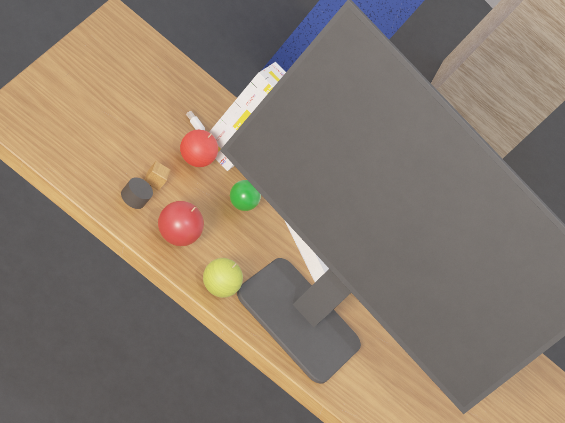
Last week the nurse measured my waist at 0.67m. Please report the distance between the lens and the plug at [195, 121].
2.36m.

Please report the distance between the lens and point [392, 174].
2m.

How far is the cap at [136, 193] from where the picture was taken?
2.12m.

